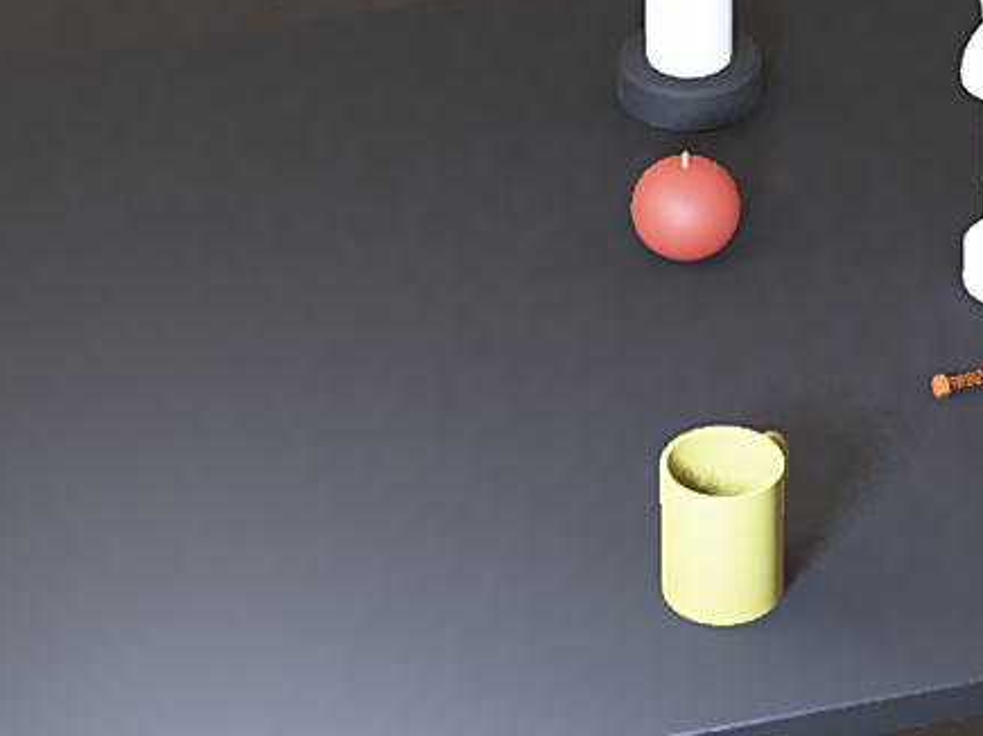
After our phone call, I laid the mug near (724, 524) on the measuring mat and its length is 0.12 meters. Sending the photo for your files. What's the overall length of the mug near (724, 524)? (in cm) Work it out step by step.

Actual size = 12.0 cm (from the question)
Answer: 12.0 cm
